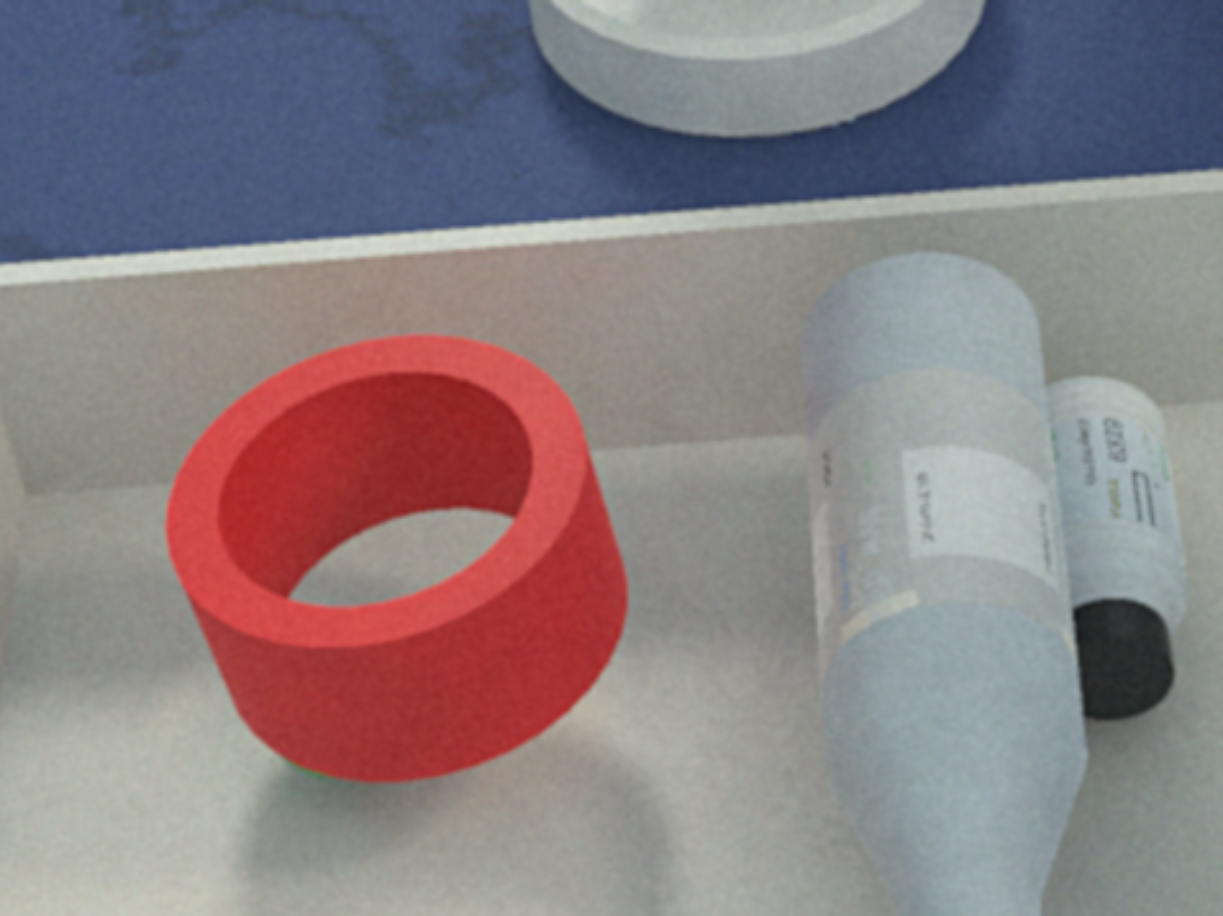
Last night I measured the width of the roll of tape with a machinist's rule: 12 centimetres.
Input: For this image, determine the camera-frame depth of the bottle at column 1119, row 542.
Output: 120.9 centimetres from the camera.
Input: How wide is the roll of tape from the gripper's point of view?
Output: 12 centimetres
